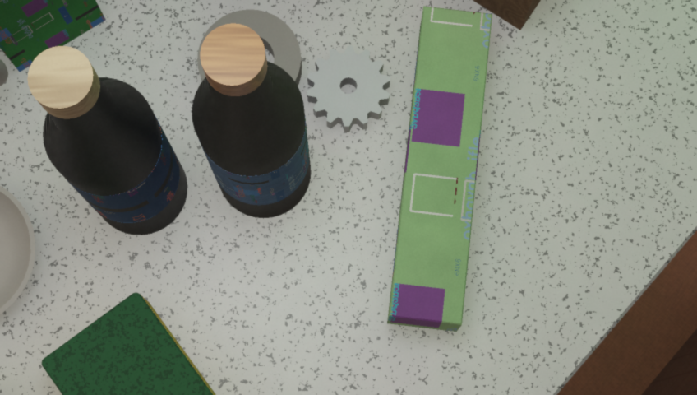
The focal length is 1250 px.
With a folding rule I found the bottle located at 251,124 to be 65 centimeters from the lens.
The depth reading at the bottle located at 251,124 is 65 centimeters.
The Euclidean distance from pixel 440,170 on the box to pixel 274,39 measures 14.3 centimeters.
